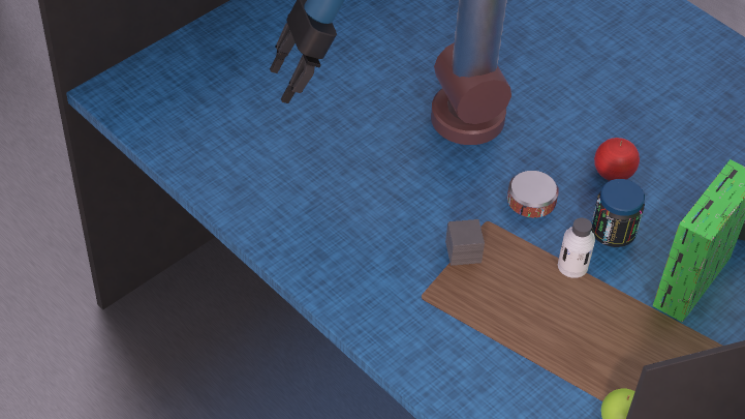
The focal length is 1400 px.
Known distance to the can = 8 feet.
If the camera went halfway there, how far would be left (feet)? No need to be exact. 4
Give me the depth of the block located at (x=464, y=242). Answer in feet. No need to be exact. 8
